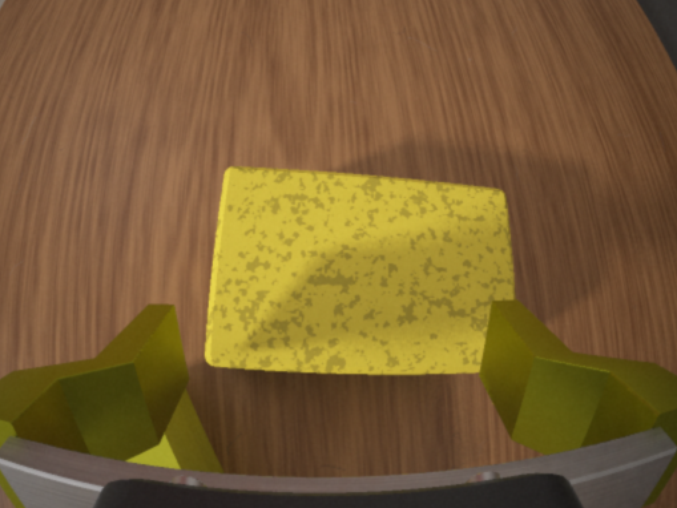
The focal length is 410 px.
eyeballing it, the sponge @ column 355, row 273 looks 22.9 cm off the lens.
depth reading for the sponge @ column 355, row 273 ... 12.2 cm.
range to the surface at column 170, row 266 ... 15.5 cm.
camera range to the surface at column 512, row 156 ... 18.7 cm.
